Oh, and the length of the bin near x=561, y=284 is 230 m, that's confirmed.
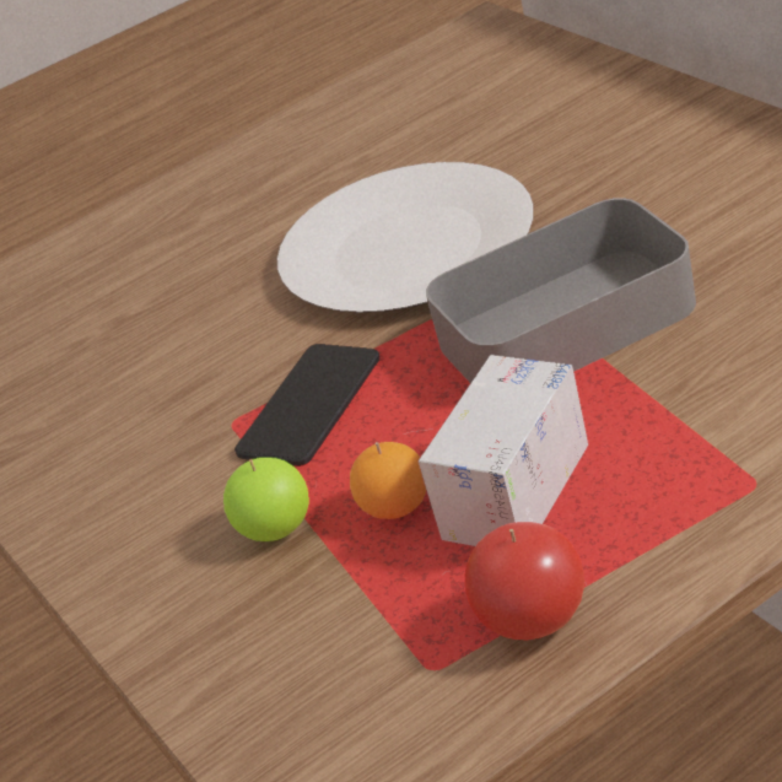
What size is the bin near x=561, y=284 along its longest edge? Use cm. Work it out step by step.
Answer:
230 m can't be right, so I'll go by the picture.
Depth ≈ 131.0 cm
Endpoints: (442, 352), (686, 241)
Size in pixels = √((686 − 442)² + (352 − 241)²) = 268 px
Focal length ≈ 1550 px
Actual size = depth × size in pixels / focal length = 131.0 × 268 / 1550 = 22.7 cm
